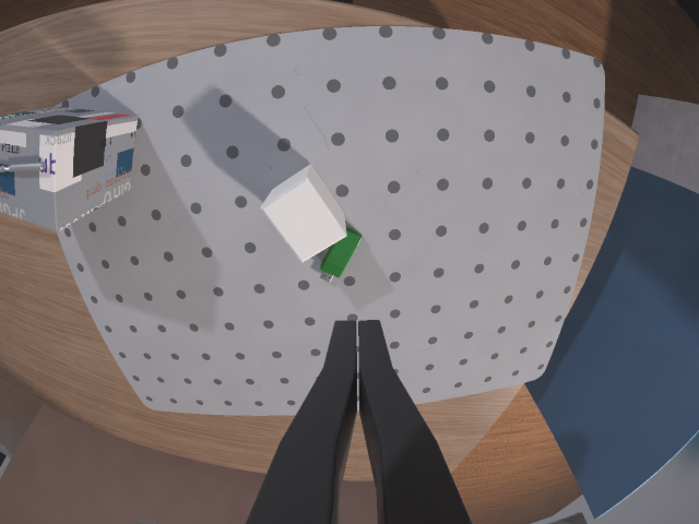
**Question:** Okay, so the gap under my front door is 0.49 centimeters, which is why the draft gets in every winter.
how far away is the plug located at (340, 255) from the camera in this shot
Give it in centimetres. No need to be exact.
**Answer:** 21 centimeters.

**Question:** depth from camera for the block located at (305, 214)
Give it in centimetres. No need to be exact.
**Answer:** 16 centimeters.

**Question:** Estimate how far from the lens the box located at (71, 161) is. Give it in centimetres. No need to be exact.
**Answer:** 11 centimeters.

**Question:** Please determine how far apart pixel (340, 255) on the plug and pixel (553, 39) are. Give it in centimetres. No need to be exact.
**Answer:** 112 centimeters.

